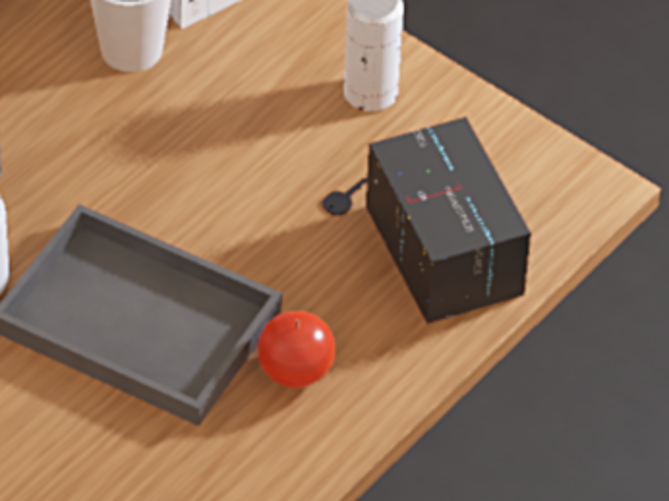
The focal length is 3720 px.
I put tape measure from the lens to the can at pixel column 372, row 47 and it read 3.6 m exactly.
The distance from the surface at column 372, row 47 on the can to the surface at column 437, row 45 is 1.4 m.
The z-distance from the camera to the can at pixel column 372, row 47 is 3.6 m.
